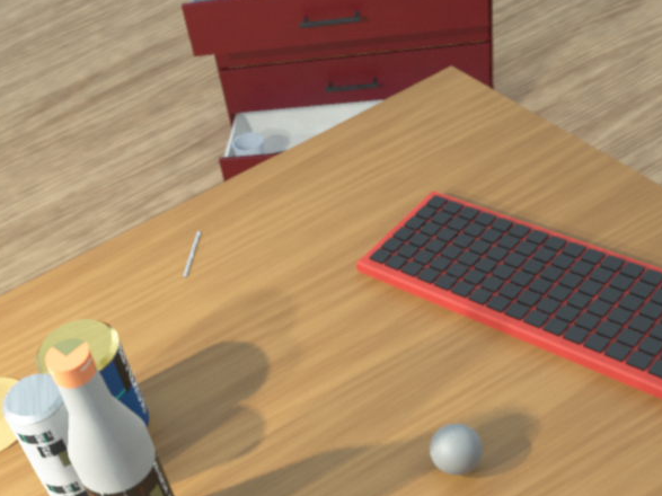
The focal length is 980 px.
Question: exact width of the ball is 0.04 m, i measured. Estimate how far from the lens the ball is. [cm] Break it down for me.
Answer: Physical span ≈ 4.0 cm (as stated)
Endpoints: (430, 449), (482, 449)
Apparent span = 482 - 430 = 52 px
Depth = focal length * physical span / apparent span = 980 * 4.0 / 52 = 75.4 cm
